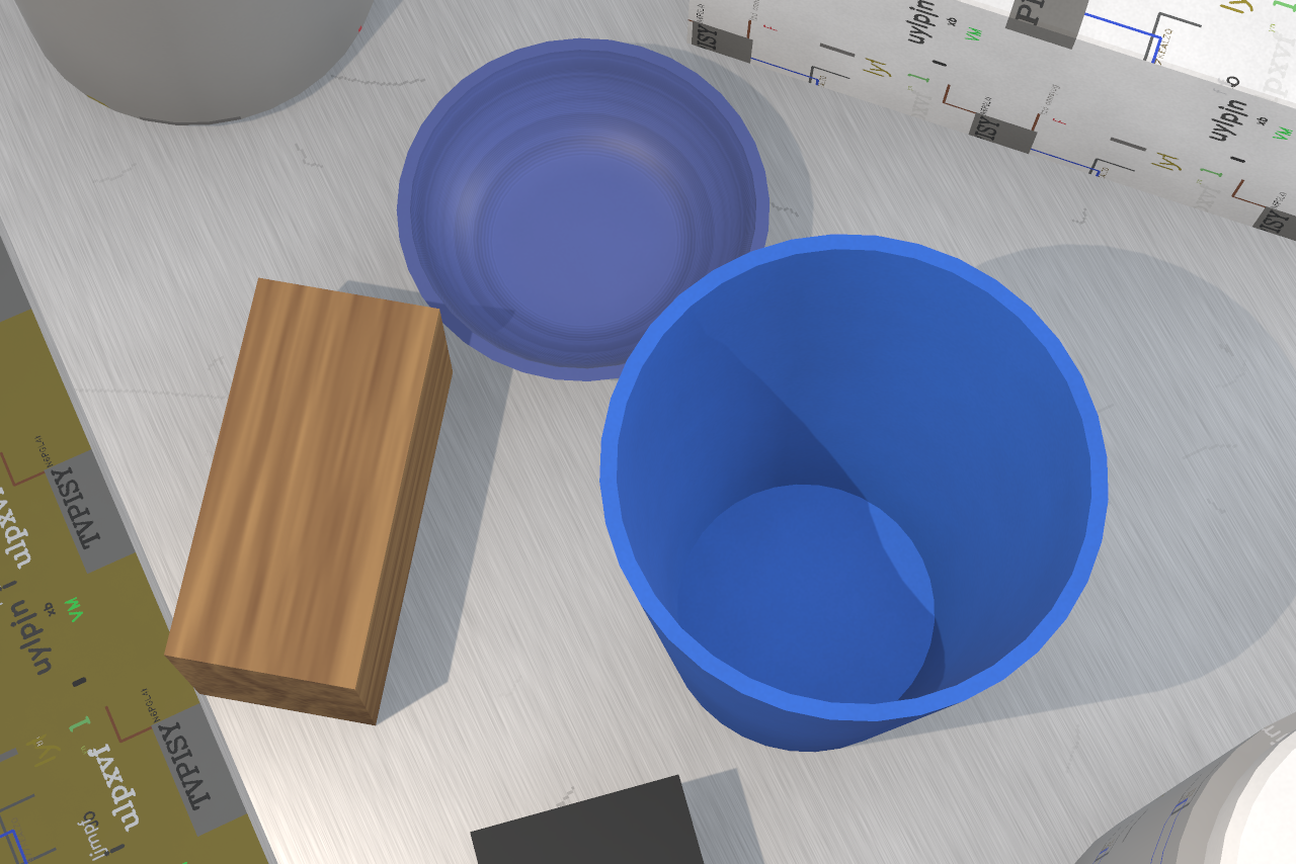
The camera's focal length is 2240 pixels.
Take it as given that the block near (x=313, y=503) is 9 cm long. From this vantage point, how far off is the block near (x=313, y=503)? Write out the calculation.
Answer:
True size ≈ 9.0 cm (given)
Edge pixels: (266, 705), (356, 295)
Apparent size = √((356 - 266)² + (705 - 295)²) = 420 px
Distance from the camera = focal length × true size / apparent size = 2240 × 9.0 / 420 = 48.0 cm
